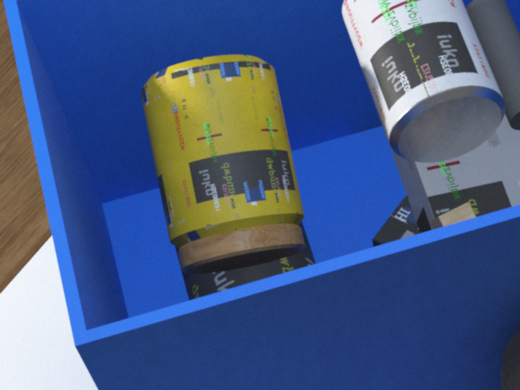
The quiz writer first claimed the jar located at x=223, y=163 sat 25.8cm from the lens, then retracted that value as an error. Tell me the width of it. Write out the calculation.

Distance ≈ 83.2 cm
Endpoints: (157, 176), (290, 149)
Size in pixels = sqrt((290 - 157)^2 + (176 - 149)^2) = 136 px
Focal length ≈ 1370 px
Real size = distance * size in pixels / focal length = 83.2 * 136 / 1370 = 8.3 cm
